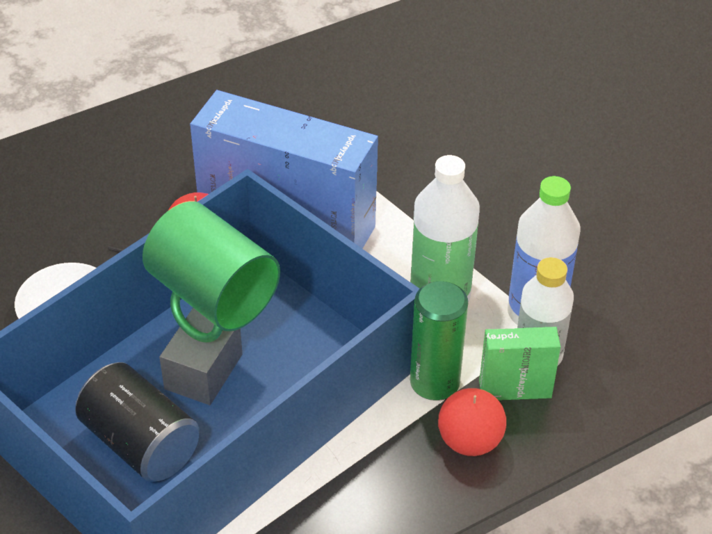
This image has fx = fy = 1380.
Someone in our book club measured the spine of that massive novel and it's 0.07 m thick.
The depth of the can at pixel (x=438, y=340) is 1.36 m.
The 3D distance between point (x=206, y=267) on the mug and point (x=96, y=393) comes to 0.17 m.
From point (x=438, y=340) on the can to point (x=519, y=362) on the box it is 0.09 m.
